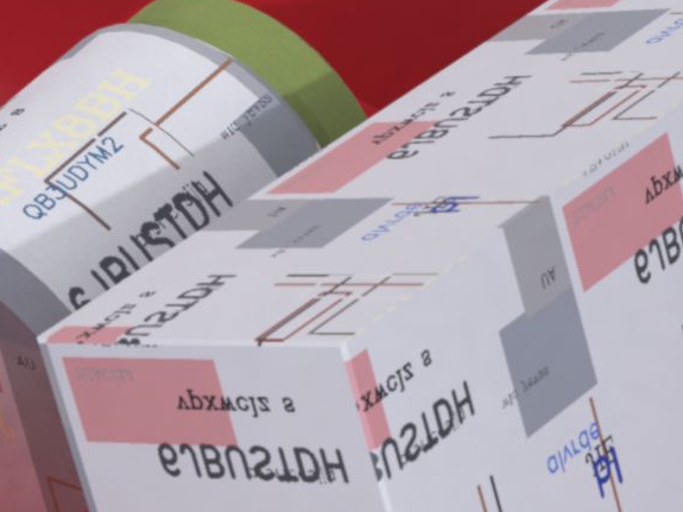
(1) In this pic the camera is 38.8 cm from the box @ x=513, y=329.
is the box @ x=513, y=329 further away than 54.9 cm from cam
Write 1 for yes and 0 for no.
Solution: 0
